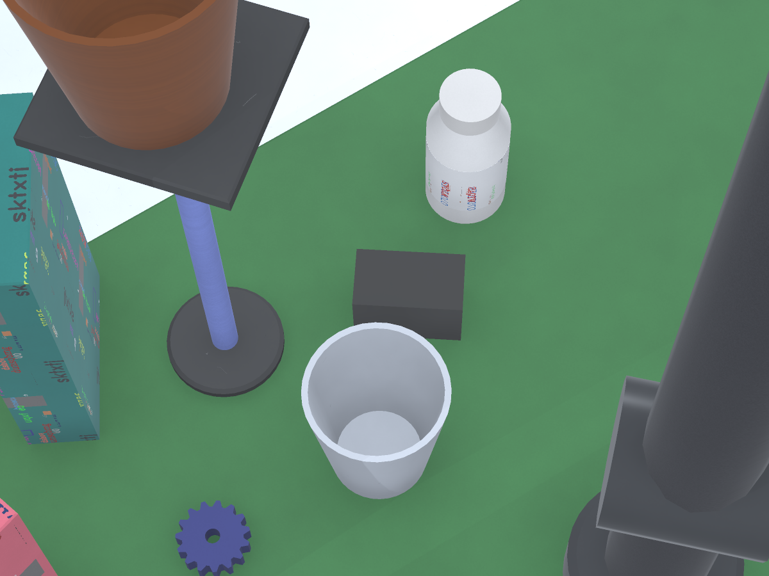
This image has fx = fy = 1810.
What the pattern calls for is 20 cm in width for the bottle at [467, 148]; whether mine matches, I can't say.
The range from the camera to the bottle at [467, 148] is 88.3 cm.
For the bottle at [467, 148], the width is 4.1 cm.
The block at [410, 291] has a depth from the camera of 89.2 cm.
